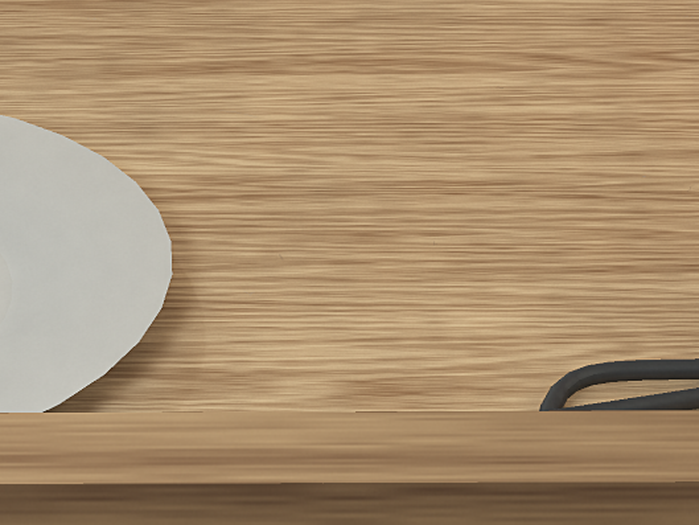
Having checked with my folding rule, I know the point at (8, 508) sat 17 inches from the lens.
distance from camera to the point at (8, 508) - 17 inches
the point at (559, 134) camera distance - 42.6 inches
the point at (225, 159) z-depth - 42.2 inches
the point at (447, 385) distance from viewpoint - 38.1 inches
